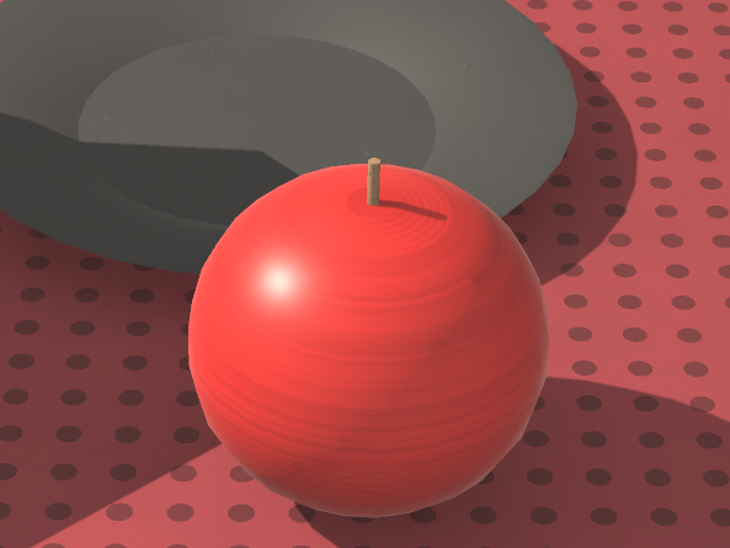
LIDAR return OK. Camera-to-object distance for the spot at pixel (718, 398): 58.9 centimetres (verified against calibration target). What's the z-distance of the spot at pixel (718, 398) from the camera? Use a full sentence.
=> The range from the camera to the spot at pixel (718, 398) is 58.9 centimetres.
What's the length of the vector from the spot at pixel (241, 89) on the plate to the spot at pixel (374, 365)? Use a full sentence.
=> Measured in 3D, the distance from the spot at pixel (241, 89) on the plate to the spot at pixel (374, 365) is 19.5 centimetres.
